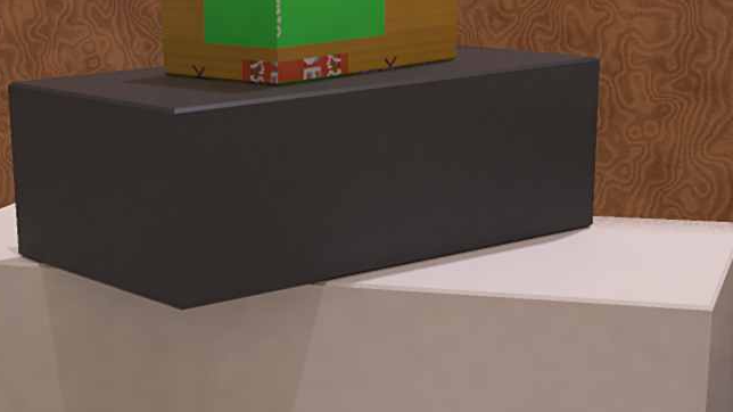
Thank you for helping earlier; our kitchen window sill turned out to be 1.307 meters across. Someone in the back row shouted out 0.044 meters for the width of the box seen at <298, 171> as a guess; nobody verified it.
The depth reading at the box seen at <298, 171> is 0.347 meters.
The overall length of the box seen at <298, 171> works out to 0.141 meters.
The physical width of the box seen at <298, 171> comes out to 0.043 meters.
